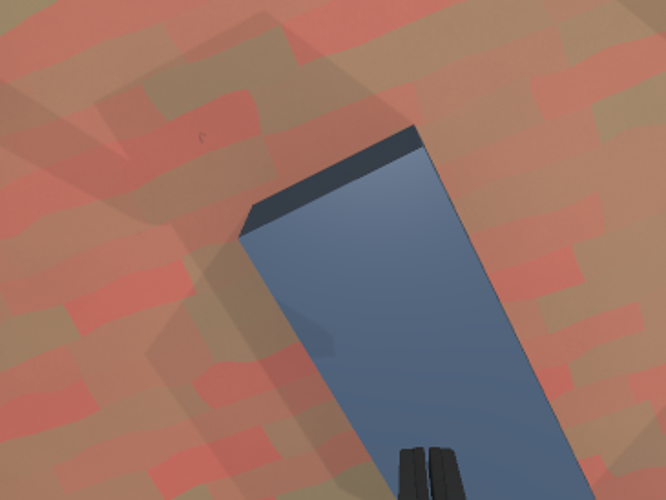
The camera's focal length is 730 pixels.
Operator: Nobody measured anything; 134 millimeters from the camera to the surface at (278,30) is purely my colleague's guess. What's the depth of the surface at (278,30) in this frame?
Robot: 160 millimeters.
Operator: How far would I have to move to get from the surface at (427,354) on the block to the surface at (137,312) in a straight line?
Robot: 75 millimeters.
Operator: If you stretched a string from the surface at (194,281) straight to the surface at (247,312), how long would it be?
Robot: 15 millimeters.
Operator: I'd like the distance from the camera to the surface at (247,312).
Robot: 185 millimeters.
